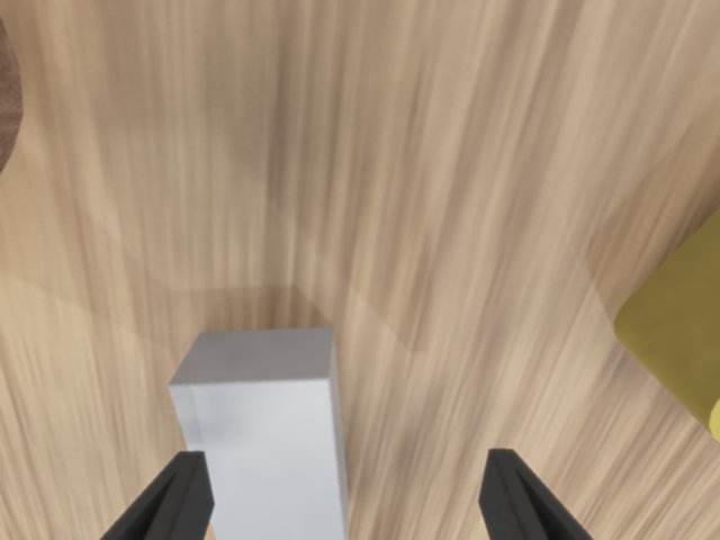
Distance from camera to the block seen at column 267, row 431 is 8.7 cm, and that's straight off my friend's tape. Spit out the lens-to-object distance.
8.7 cm.
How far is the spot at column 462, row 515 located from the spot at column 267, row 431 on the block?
8 cm.
